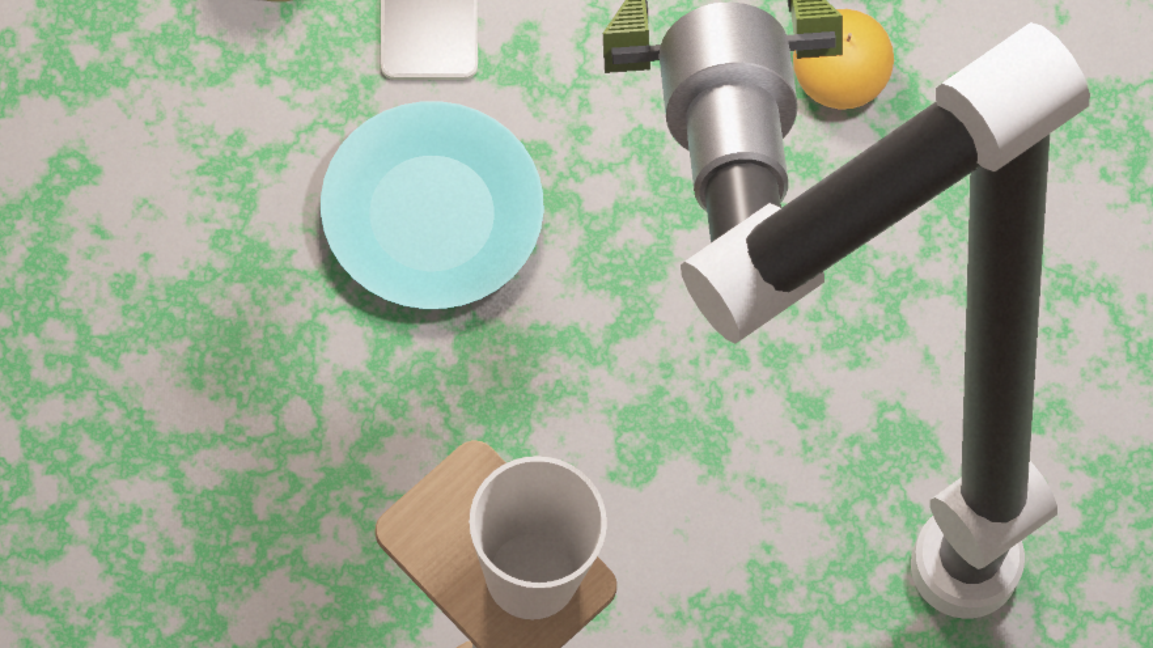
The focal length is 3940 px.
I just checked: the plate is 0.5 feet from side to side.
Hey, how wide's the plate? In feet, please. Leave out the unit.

0.5

